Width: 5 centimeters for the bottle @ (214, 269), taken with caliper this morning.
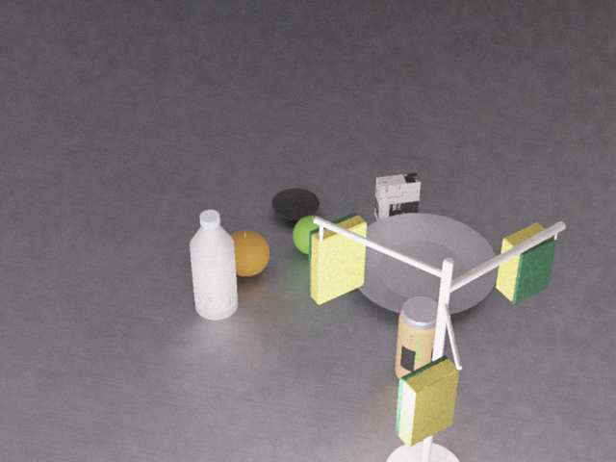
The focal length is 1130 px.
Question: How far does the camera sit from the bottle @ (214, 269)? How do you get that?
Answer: Actual size ≈ 5.0 cm (your figure)
Edge pixels: (191, 266), (233, 262)
Apparent size = √((233 − 191)² + (266 − 262)²) = 42 px
Depth = focal length × actual size / apparent size = 1130 × 5.0 / 42 = 134.5 cm
